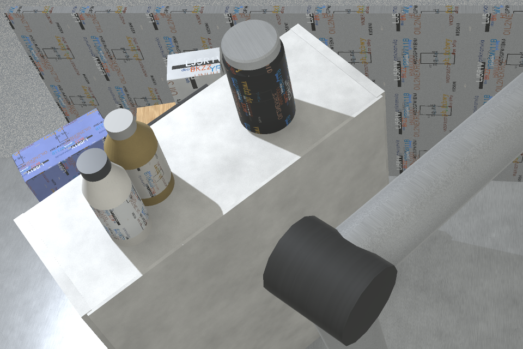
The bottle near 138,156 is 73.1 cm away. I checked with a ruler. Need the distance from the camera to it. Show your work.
Distance from the camera ≈ 73.1 cm (given)
No estimate is needed, so the answer is 73.1 cm.
